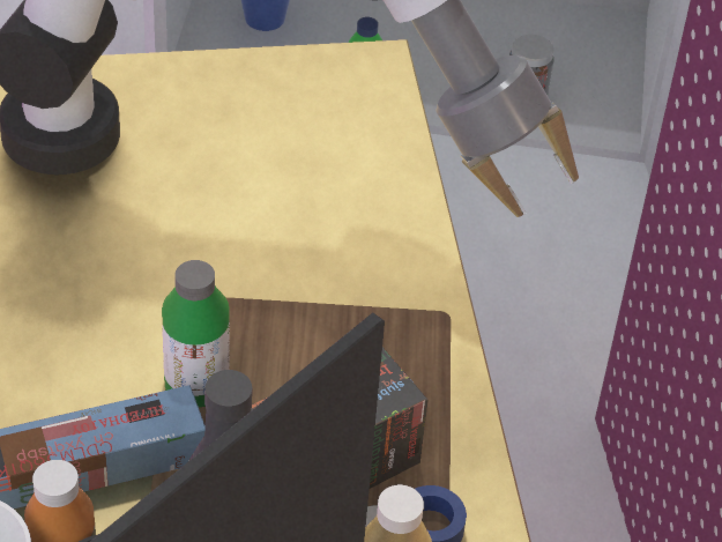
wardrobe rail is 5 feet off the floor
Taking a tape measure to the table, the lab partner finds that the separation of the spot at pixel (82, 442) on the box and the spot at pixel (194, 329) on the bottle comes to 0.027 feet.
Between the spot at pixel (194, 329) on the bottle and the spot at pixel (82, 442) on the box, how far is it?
That 0.027 feet doesn't fit this picture. I'd estimate 0.4 feet.
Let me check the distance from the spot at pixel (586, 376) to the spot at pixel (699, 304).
1.6 feet
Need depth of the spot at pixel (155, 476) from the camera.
4.6 feet
